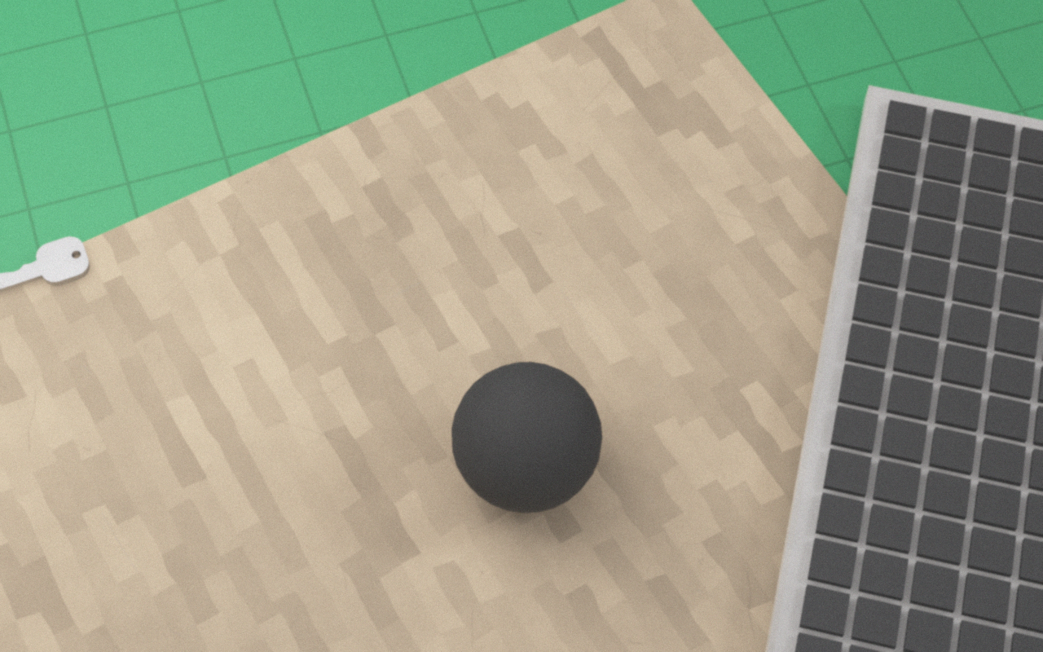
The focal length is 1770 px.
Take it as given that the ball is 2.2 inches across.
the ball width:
2.2 inches
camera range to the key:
29 inches
